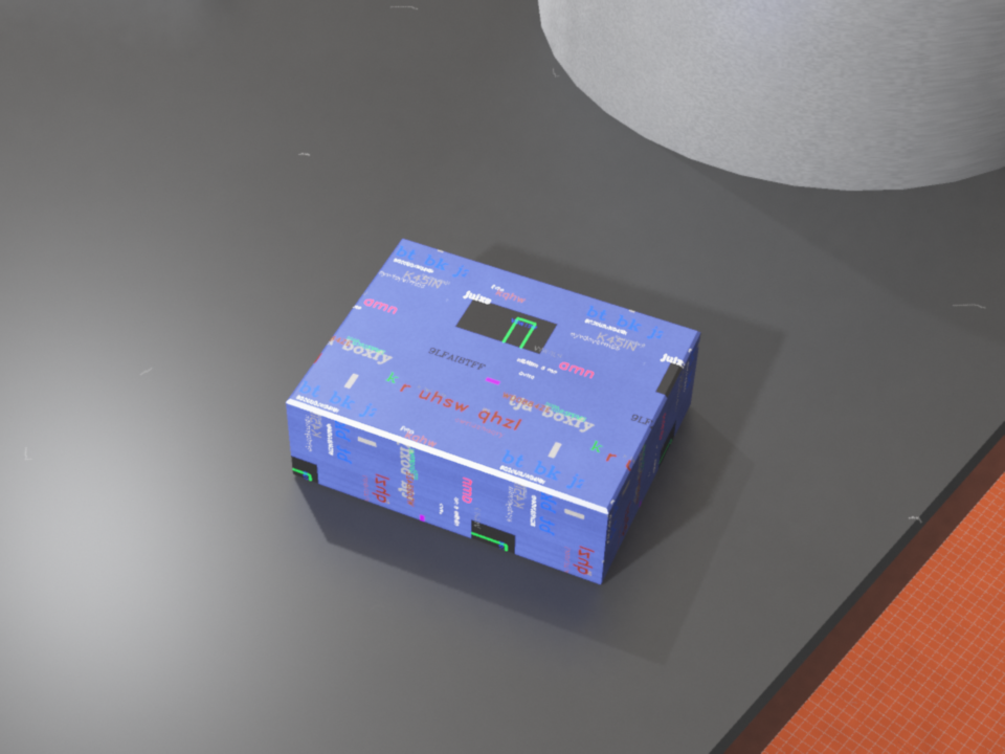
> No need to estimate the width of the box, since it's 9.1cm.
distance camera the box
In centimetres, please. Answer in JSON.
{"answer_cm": 45}
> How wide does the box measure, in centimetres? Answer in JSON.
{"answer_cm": 9.1}
